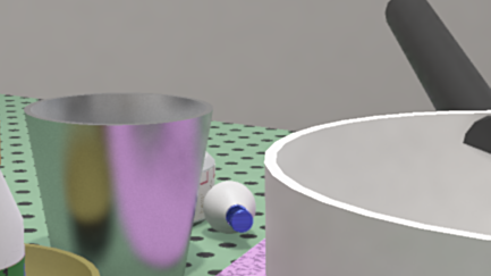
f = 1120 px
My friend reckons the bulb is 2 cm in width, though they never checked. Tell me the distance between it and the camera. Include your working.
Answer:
Actual span ≈ 2.7 cm
Endpoints: (203, 207), (255, 207)
Span in the image = 255 - 203 = 52 px
Distance = focal length · actual span / span in the image = 1120 · 2.7 / 52 = 58.2 cm
